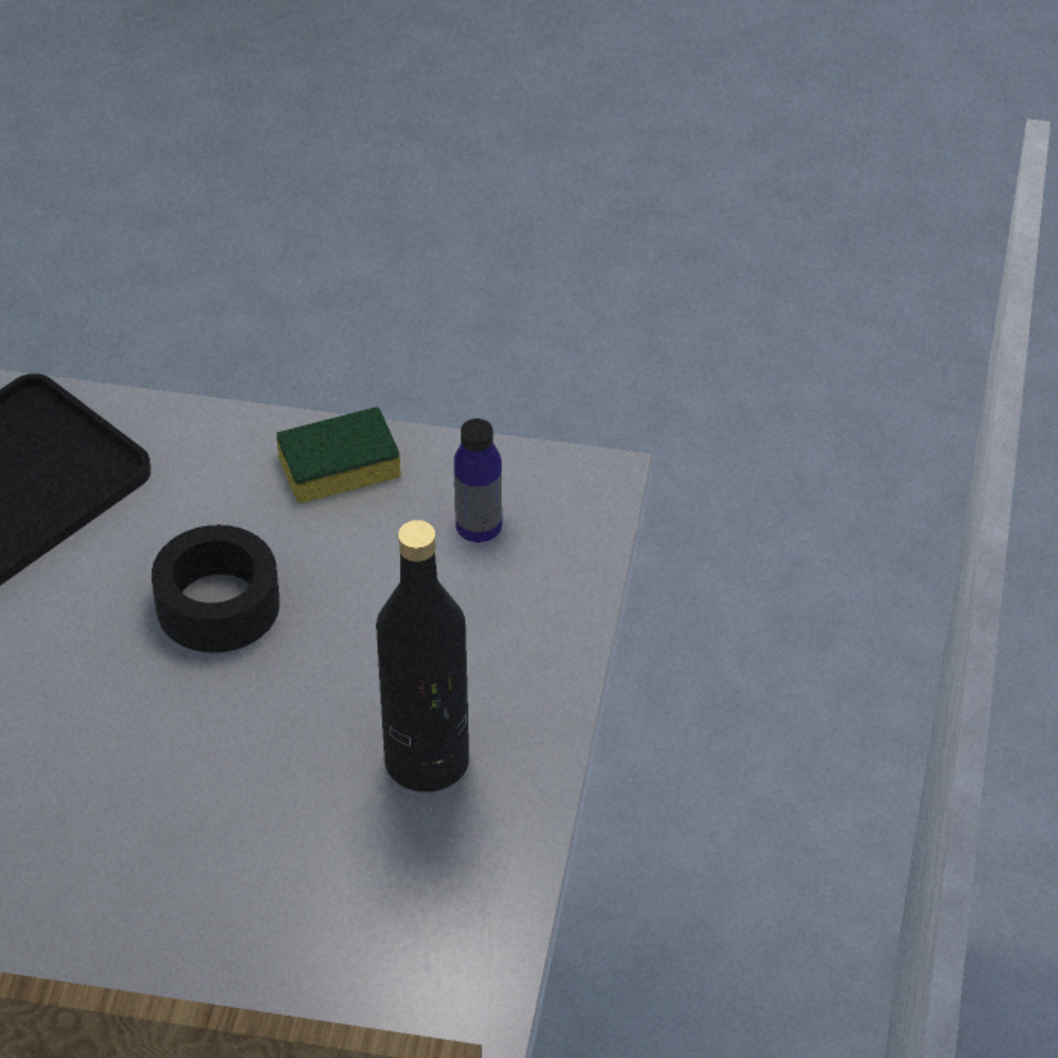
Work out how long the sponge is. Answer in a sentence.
The overall length of the sponge works out to 11 cm.

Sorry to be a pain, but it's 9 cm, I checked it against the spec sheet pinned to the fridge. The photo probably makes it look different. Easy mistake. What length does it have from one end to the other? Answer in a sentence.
The true length of the sponge, not its pixel size, is 9 cm.

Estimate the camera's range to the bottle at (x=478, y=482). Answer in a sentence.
The depth of the bottle at (x=478, y=482) is 234 cm.

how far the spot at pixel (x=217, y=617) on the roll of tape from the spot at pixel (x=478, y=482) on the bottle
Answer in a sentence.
Between the spot at pixel (x=217, y=617) on the roll of tape and the spot at pixel (x=478, y=482) on the bottle, the distance is 22 cm.

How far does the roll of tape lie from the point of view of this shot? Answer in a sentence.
Measured from the camera, the roll of tape is 229 cm away.

